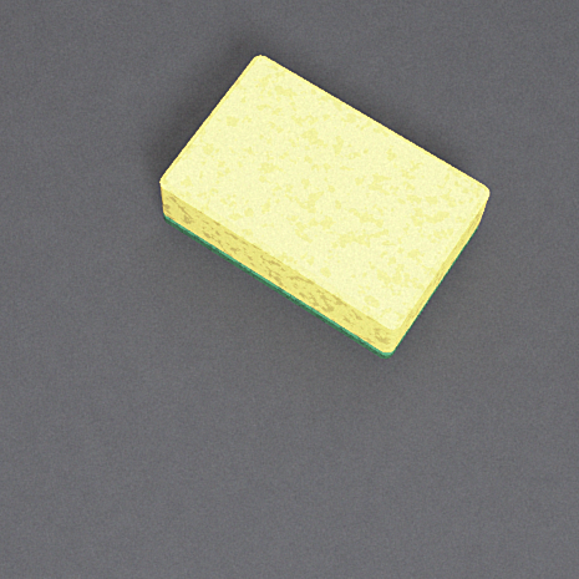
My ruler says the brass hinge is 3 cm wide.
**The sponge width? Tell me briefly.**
It measures about 7.1 cm.

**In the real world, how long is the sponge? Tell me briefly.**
My estimate is 10.3 cm.

